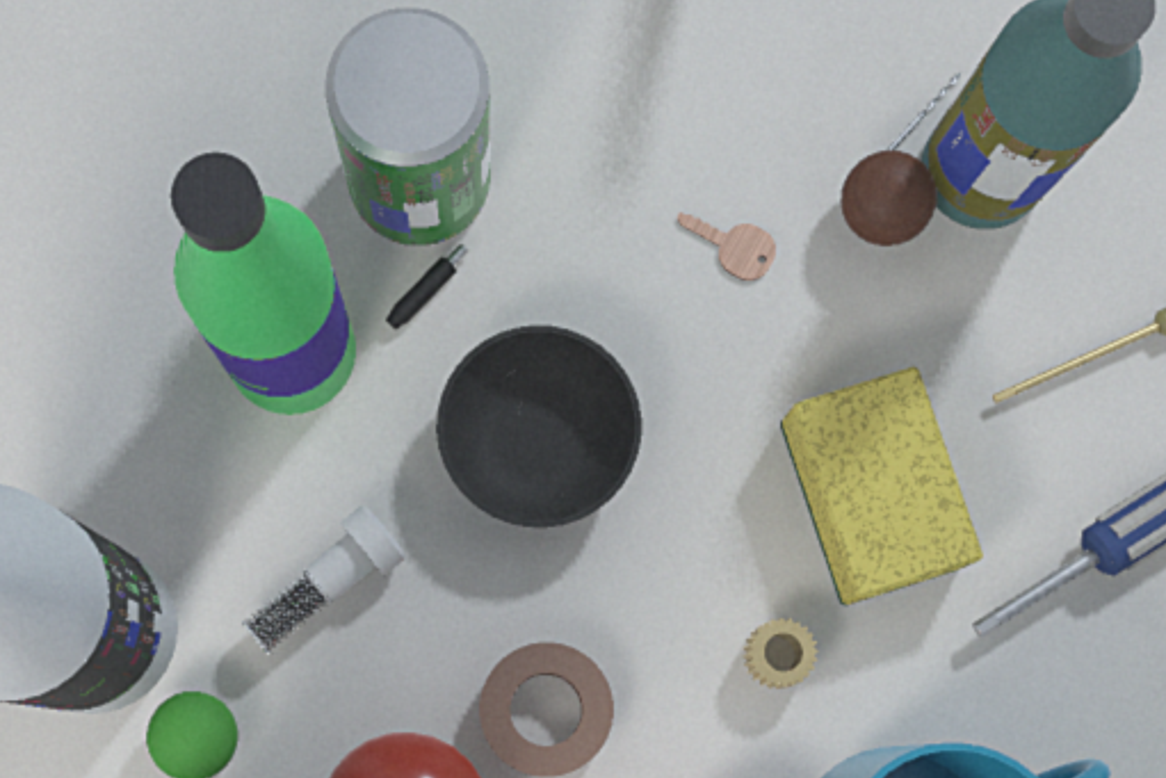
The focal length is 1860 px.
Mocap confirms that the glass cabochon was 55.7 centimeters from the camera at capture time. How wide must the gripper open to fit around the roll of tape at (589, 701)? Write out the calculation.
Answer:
Distance ≈ 81.6 cm
Opposite edges: (480, 709), (612, 709)
Size in the image = 612 − 480 = 132 px
Actual size = distance × size in the image ÷ focal length = 81.6 × 132 ÷ 1860 = 5.8 cm
